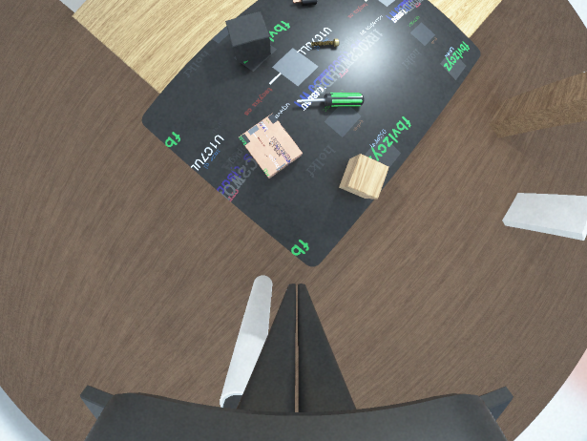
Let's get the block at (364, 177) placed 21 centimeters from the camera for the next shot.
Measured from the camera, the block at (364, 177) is 36 centimeters away.
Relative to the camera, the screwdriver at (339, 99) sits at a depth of 38 centimeters.
